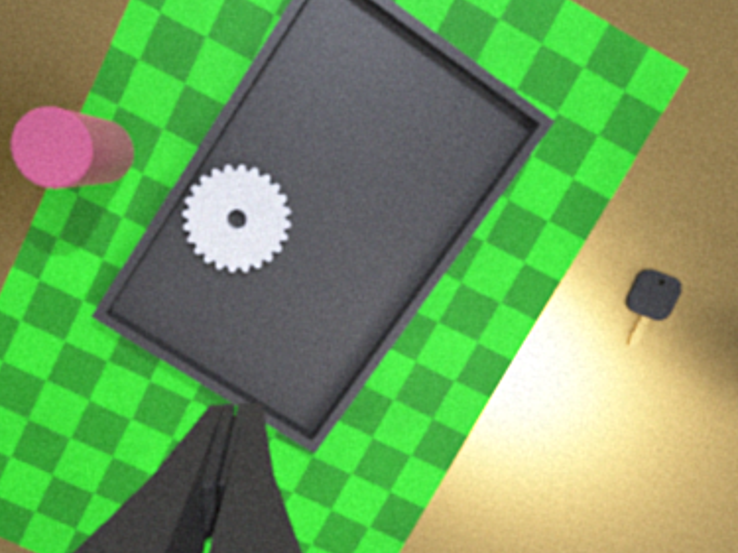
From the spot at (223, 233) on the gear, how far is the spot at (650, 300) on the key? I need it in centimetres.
The distance is about 24.3 cm.
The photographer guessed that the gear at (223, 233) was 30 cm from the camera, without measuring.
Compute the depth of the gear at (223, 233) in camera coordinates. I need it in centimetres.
It's roughly 27.4 cm from the lens.
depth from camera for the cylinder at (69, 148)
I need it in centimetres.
Around 20.6 cm.
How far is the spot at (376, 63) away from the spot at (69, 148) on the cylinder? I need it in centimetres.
Straight line: 15.7 cm.
